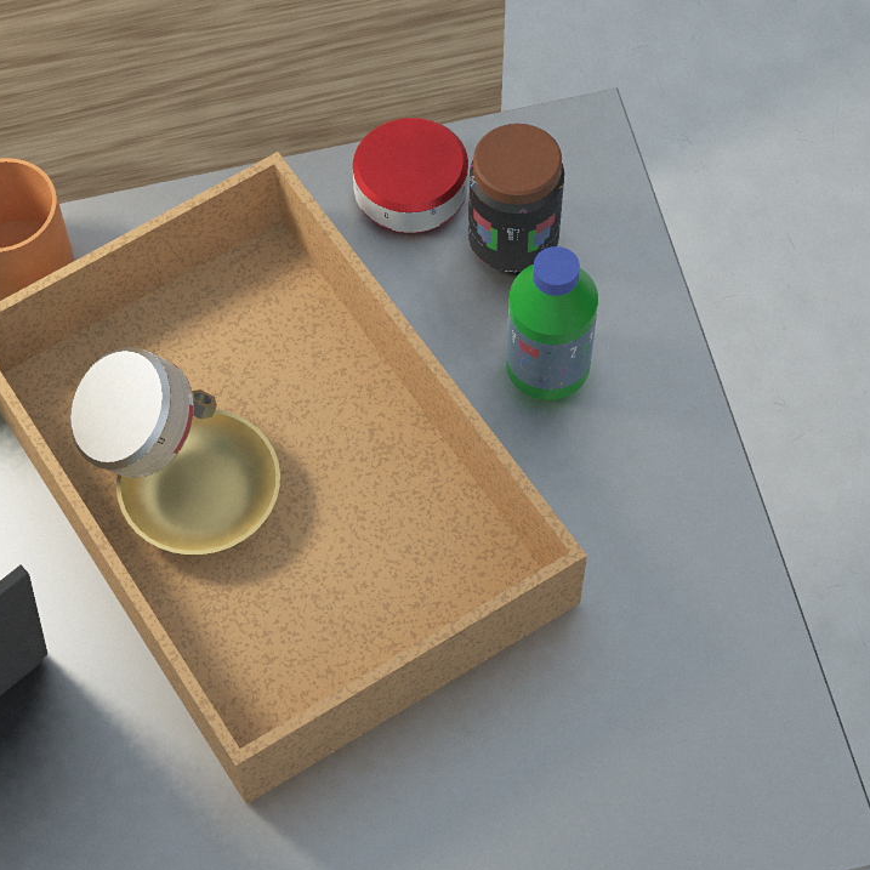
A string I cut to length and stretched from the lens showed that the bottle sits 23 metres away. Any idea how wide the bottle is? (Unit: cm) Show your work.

23 metres can't be right, so I'll go by the picture.
Depth ≈ 136.4 cm
Edge pixels: (508, 319), (594, 327)
Size in the image = √((594 - 508)² + (327 - 319)²) = 86 px
Focal length ≈ 2040 px
True size = depth × size in the image / focal length = 136.4 × 86 / 2040 = 5.8 cm
